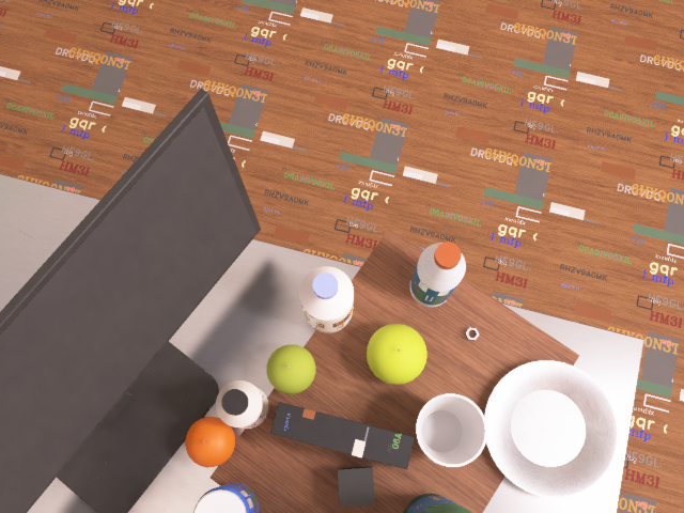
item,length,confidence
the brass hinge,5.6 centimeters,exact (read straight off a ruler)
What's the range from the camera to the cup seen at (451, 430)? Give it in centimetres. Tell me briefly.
Estimated at 92 centimeters.

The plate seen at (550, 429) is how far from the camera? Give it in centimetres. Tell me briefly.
Approximately 92 centimeters.

